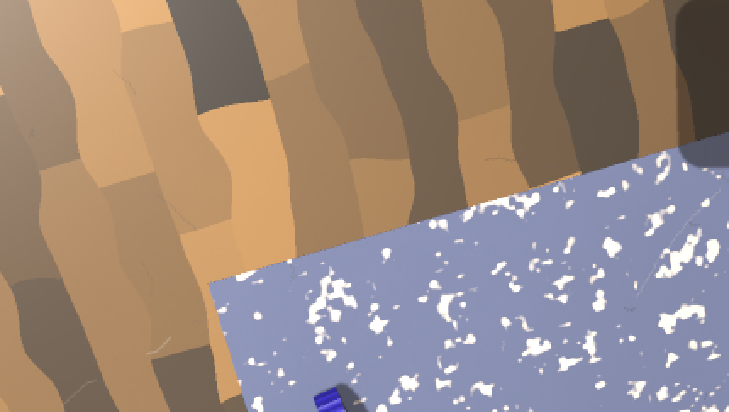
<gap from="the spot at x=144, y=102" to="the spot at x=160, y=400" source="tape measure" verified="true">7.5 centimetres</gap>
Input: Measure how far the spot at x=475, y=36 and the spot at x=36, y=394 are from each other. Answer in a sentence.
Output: I get 13.6 centimetres.
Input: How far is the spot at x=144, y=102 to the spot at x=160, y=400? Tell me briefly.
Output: Straight line: 7.5 centimetres.
